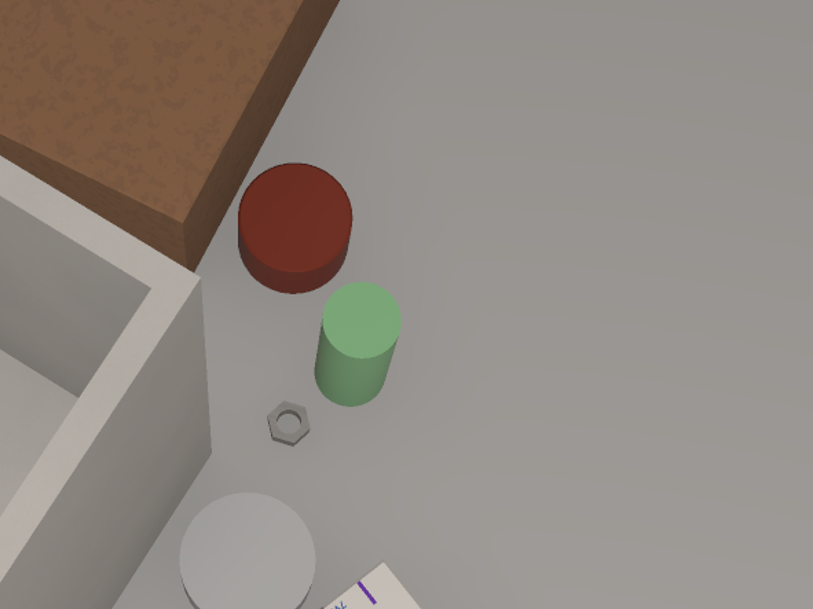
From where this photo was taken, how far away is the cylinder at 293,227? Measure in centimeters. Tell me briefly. Somewhere near 69.9 centimetres.
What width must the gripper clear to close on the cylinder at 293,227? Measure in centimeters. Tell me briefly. I'd estimate 3.7 centimetres.
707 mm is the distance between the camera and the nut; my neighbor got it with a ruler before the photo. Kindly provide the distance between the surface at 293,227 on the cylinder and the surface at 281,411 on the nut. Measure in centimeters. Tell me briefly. I get 6.2 centimetres.
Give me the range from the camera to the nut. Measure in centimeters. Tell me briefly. No need to estimate: it's 70.7 centimetres.
